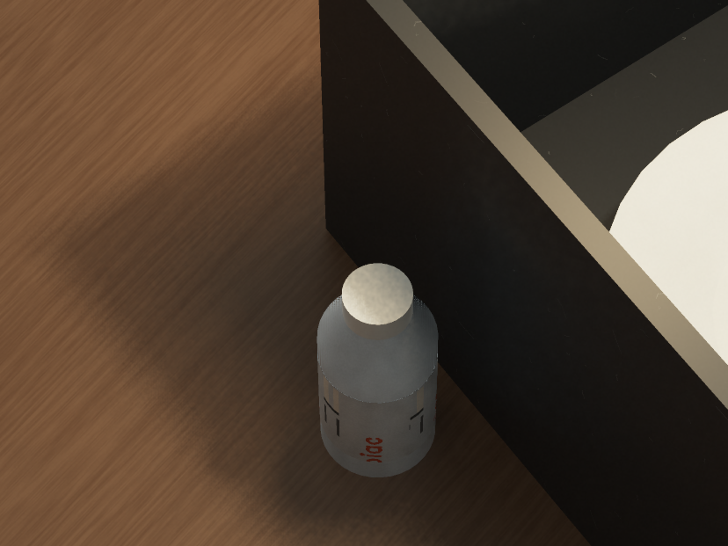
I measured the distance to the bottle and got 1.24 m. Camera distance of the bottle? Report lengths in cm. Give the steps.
Distance from the camera: about 124.0 cm (from the question)
So the depth is 124.0 cm.
